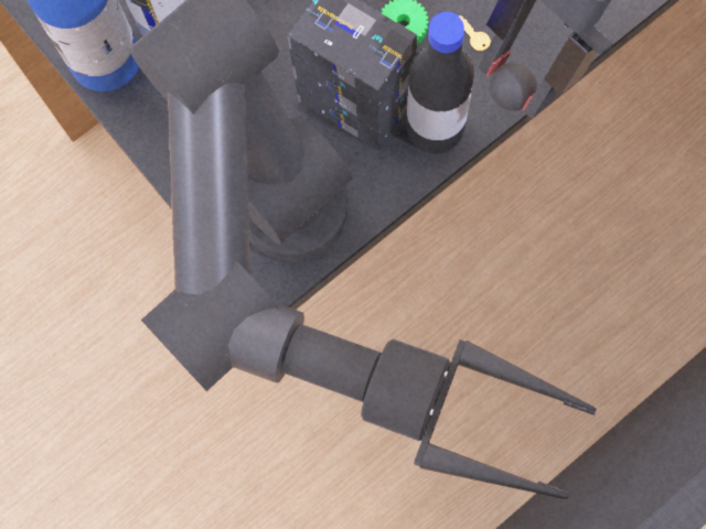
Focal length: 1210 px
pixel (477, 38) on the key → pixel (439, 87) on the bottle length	7.9in.
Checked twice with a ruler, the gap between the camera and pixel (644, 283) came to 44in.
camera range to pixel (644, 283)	44in.
